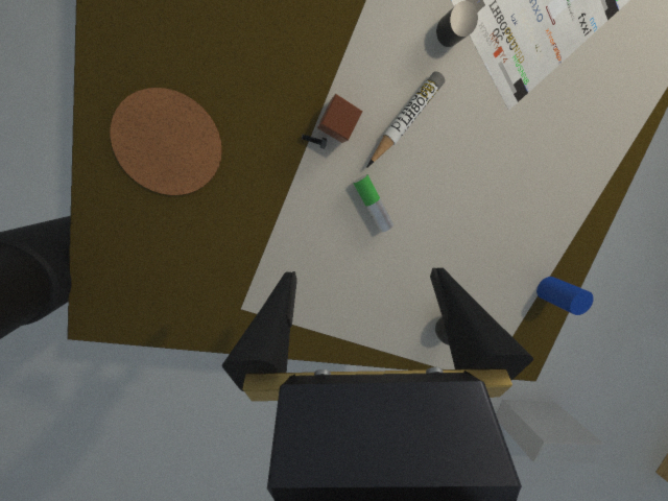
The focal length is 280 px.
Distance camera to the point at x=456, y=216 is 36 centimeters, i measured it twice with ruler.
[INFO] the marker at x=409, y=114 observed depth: 30 centimeters.
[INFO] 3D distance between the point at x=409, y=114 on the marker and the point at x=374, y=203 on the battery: 10 centimeters.
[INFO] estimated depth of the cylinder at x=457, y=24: 27 centimeters.
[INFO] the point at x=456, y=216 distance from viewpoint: 36 centimeters.
